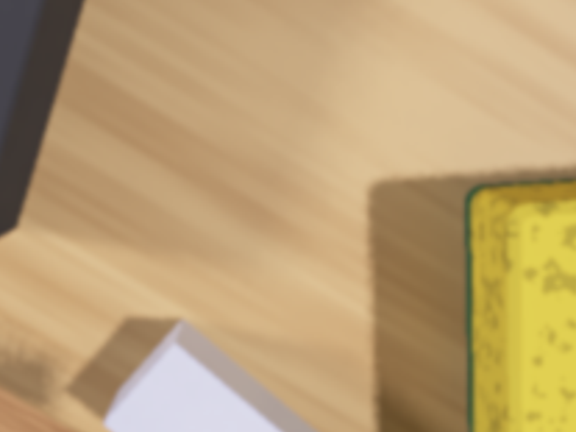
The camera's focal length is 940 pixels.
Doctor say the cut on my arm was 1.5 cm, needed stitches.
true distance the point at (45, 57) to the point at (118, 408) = 7.1 cm.
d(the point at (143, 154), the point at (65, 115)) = 1.9 cm.
